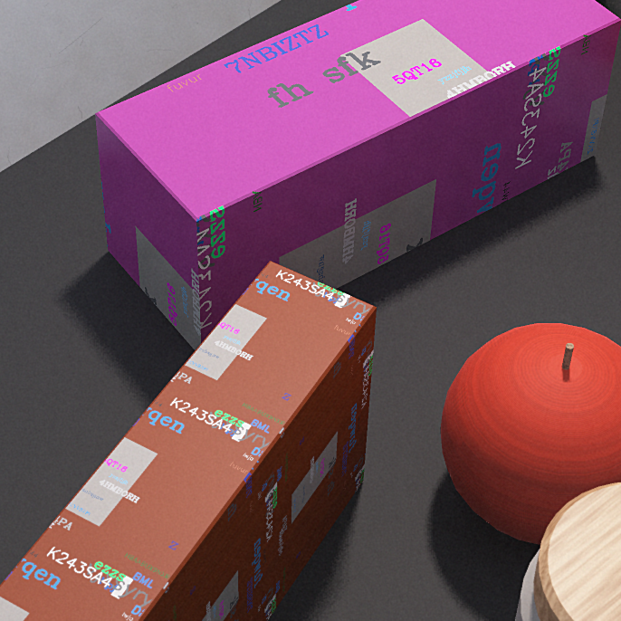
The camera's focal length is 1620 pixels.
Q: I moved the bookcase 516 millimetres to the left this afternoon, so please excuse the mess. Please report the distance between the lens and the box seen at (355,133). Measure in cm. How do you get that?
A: Physical span ≈ 21.9 cm
Endpoints: (108, 247), (620, 24)
Span in pixels = √((620 − 108)² + (247 − 24)²) = 558 px
Distance from the camera = focal length × physical span ÷ span in pixels = 1620 × 21.9 ÷ 558 = 63.6 cm
